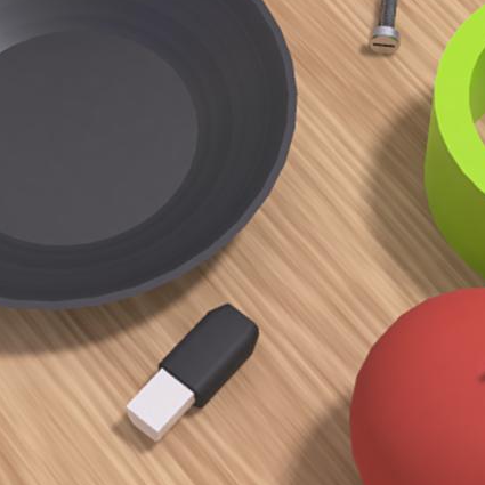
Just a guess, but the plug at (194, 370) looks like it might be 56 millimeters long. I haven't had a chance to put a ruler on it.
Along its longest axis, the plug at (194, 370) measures 49 millimeters.
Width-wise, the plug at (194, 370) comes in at 19 millimeters.
